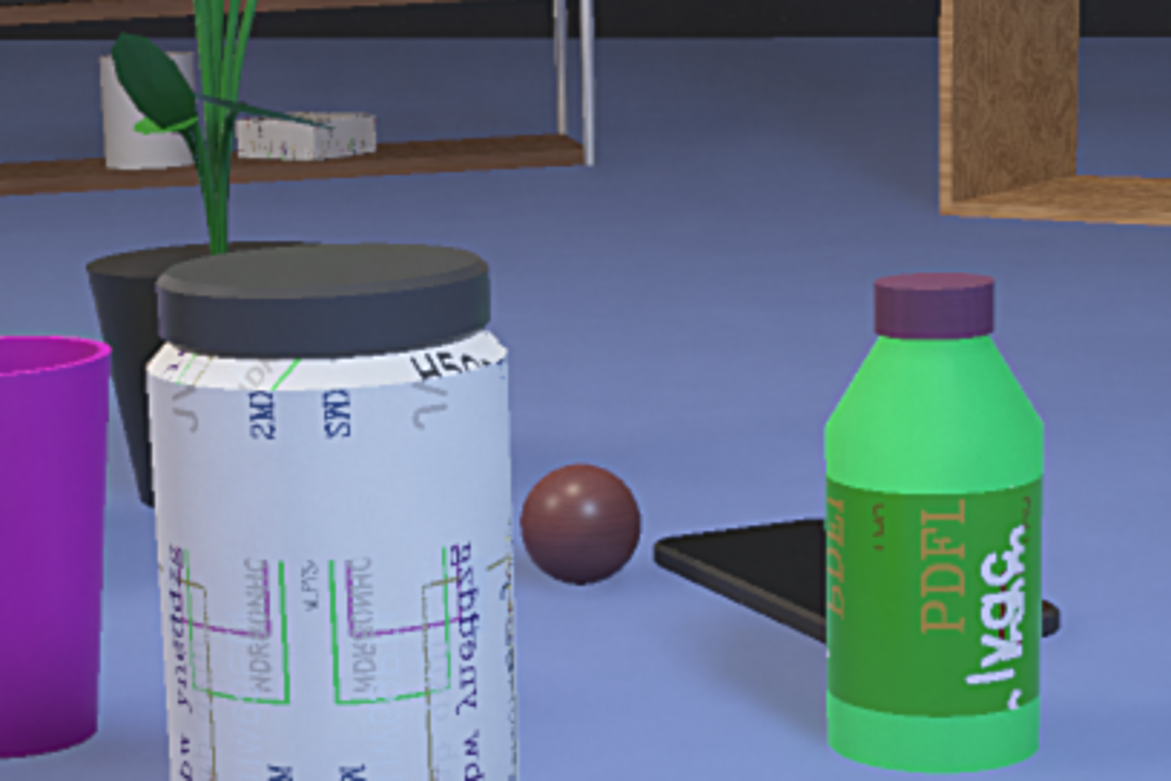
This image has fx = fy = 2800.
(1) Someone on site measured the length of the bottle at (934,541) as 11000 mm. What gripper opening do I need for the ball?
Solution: Looks like 38 mm.
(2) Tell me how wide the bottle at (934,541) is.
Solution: Around 53 mm, I'd say.
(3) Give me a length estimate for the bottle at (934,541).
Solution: About 126 mm, going by the photo. Is 11000 mm a typo?
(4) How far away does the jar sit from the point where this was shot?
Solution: Estimated at 567 mm.
